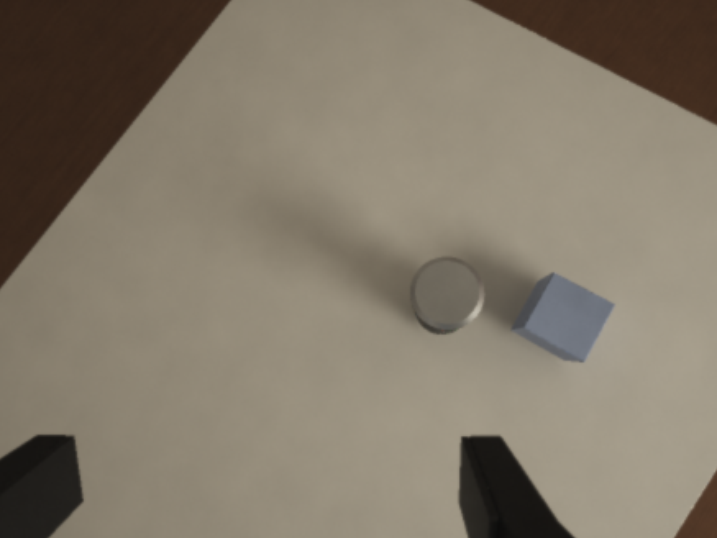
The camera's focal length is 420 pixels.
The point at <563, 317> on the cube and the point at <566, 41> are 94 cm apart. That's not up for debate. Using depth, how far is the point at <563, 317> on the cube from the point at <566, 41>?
94 cm.

